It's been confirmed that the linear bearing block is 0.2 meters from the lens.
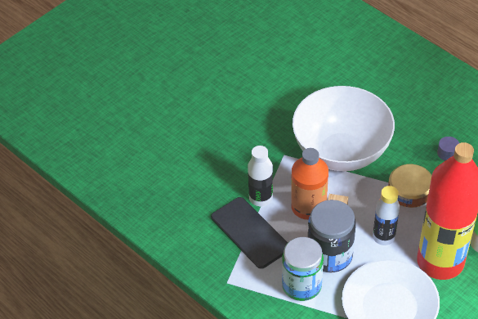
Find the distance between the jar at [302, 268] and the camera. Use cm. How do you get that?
True size ≈ 6.9 cm
Edge pixels: (282, 269), (322, 269)
Apparent size = 322 − 282 = 40 px
Focal length ≈ 1080 px
Distance from the camera = focal length × true size / apparent size = 1080 × 6.9 / 40 = 186.3 cm
